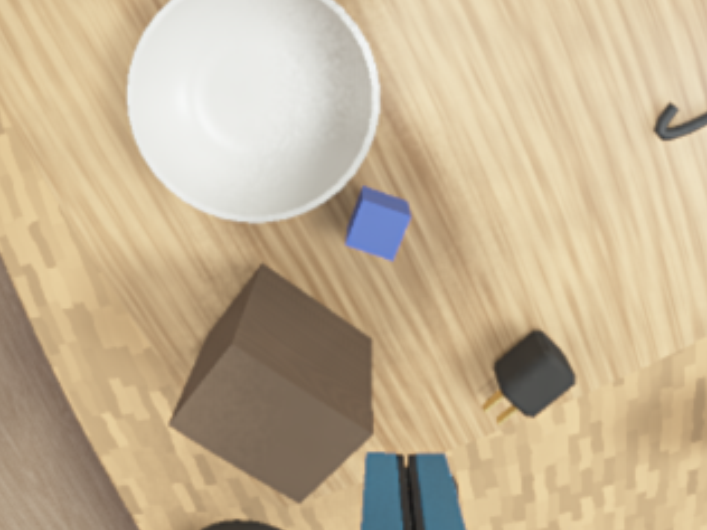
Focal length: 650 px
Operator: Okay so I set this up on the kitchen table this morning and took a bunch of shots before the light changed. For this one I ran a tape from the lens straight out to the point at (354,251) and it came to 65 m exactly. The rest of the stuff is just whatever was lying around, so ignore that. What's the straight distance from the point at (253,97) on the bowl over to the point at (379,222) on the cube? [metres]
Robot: 0.085 m.
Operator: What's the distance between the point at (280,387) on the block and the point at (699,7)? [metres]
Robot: 0.276 m.
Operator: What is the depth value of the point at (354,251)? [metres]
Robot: 65 m can't be right. It looks like about 0.334 m.
